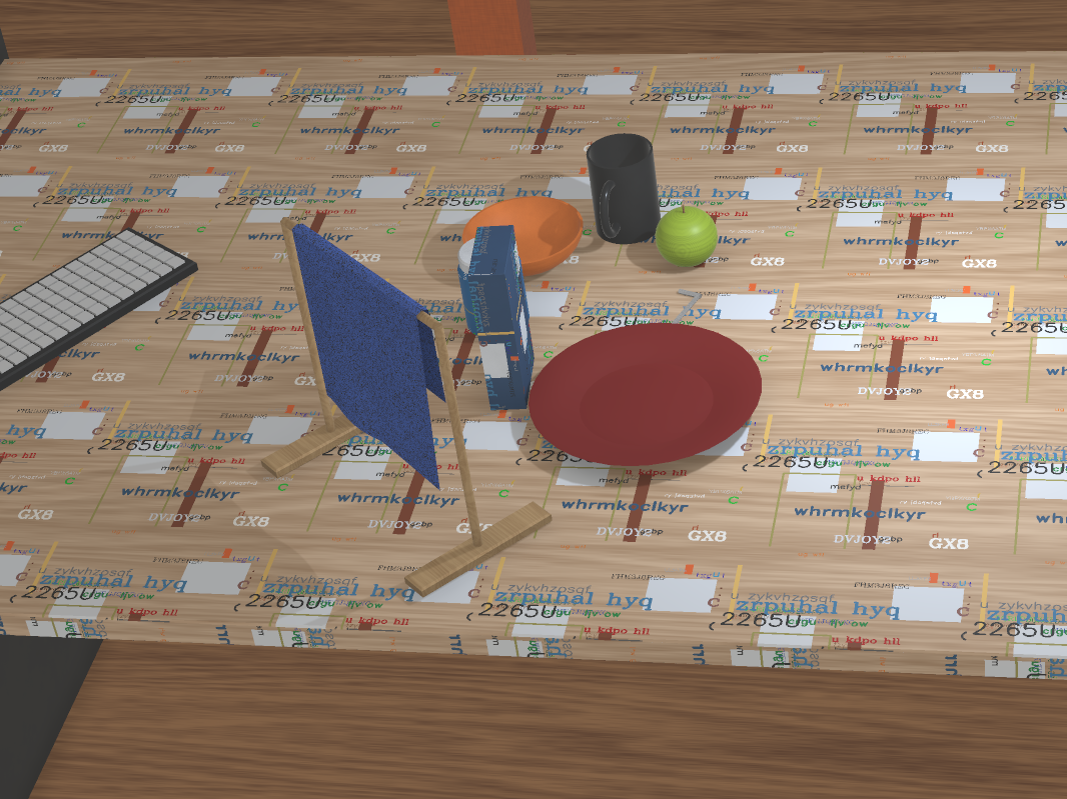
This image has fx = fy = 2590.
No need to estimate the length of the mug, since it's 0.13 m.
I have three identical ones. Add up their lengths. It works out to 0.39 m.
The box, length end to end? The true length of the box, not its pixel size, is 0.2 m.
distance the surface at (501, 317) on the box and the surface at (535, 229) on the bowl Between the surface at (501, 317) on the box and the surface at (535, 229) on the bowl, the distance is 0.36 m.
